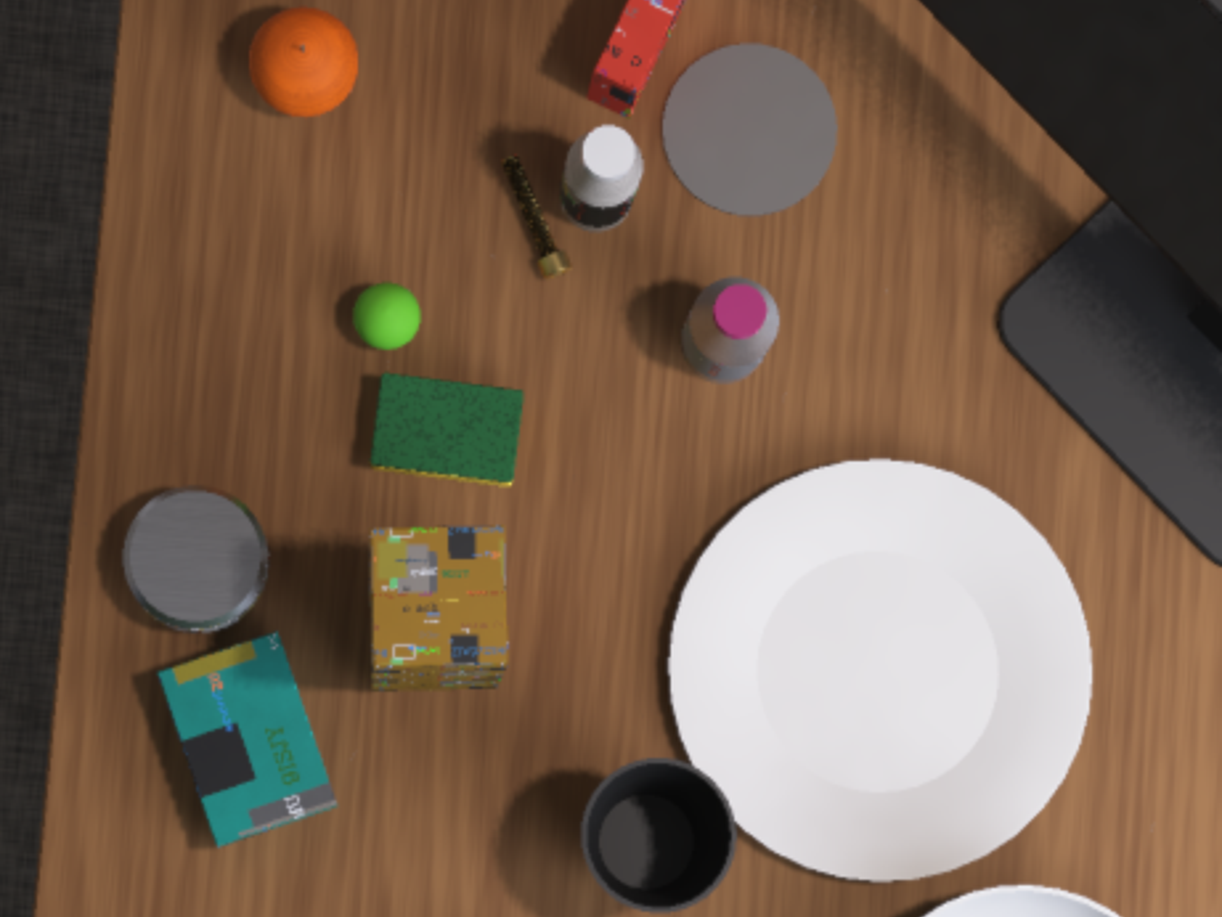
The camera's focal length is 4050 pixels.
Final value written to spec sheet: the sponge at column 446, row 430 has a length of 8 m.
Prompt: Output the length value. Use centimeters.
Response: It looks closer to 8cm, so I'd double-check that 8 m.

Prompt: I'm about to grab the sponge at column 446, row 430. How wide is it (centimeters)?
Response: Somewhere near 6cm.

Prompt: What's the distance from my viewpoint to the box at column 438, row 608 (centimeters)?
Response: Roughly 222cm from the viewpoint.

